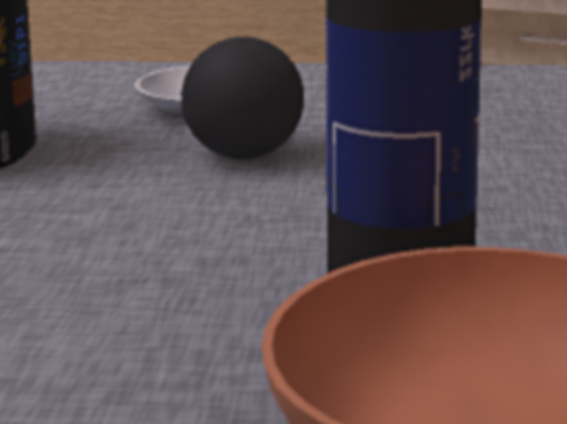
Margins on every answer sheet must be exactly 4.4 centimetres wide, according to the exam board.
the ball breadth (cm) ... 6.4
